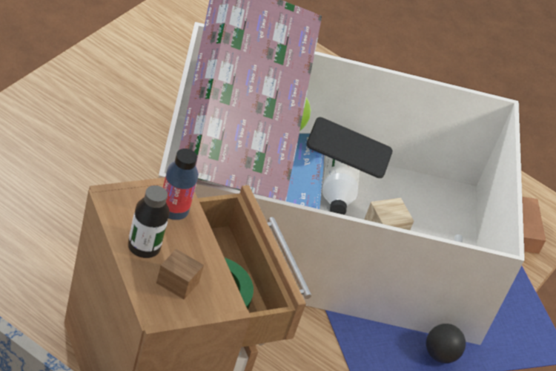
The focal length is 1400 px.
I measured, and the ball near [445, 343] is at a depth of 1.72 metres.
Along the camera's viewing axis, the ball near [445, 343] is 1.72 metres out.
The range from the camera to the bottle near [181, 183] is 1.47 metres.
